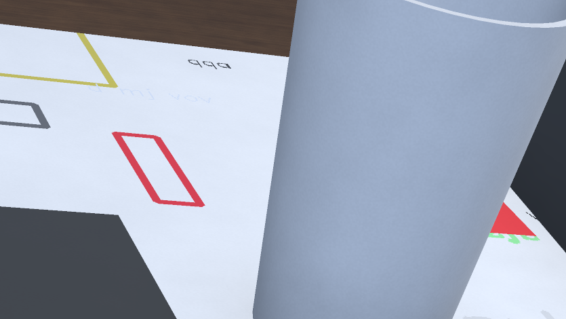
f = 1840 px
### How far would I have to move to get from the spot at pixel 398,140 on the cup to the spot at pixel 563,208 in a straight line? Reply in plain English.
Between the spot at pixel 398,140 on the cup and the spot at pixel 563,208, the distance is 7.1 inches.

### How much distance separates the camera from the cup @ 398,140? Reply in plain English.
The distance between the lens and the cup @ 398,140 is 19.3 inches.

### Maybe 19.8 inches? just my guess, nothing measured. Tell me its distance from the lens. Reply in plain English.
The depth of the cup @ 398,140 is 19.3 inches.

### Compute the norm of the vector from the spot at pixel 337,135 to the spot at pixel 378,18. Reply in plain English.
Taking depth into account, the spot at pixel 337,135 and the spot at pixel 378,18 are 1.4 inches apart.

